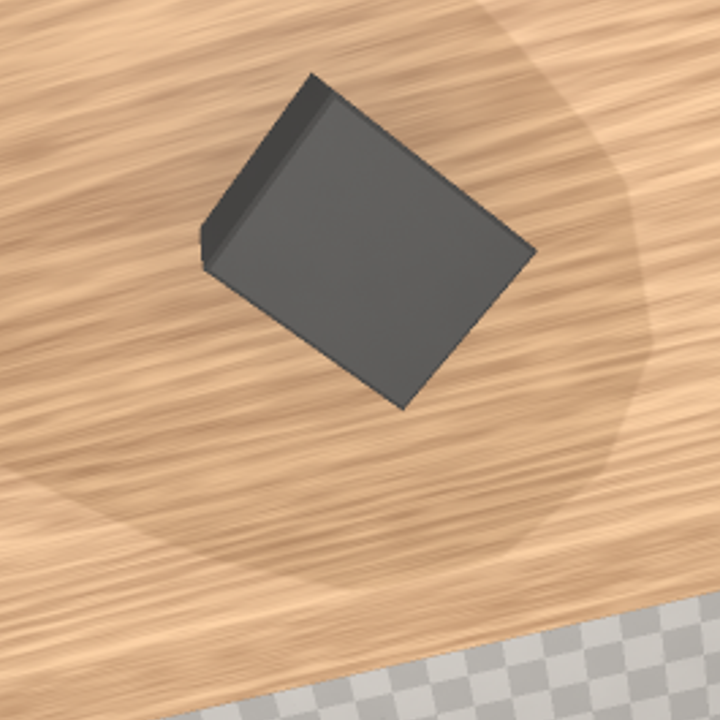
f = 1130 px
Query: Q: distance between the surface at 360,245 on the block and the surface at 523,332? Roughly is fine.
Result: 4 inches.
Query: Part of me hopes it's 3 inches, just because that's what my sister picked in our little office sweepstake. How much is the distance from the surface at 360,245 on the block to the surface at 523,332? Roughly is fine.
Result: 4 inches.
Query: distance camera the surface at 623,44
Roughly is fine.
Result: 14 inches.
